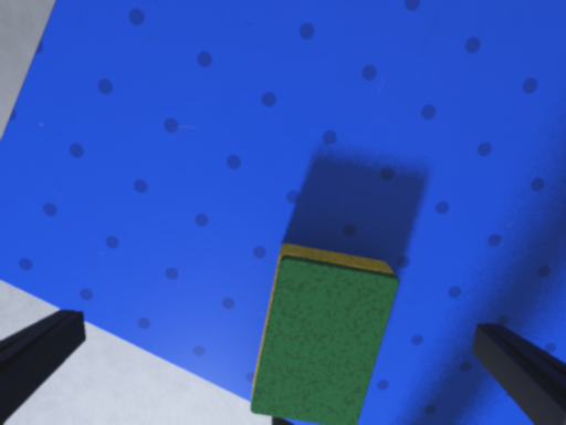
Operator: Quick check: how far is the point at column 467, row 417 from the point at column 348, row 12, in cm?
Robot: Around 29.7 cm
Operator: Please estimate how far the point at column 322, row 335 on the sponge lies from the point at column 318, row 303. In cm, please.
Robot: Around 2.2 cm
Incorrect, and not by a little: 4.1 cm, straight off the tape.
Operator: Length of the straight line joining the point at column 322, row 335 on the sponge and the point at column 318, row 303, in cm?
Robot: 4.1 cm
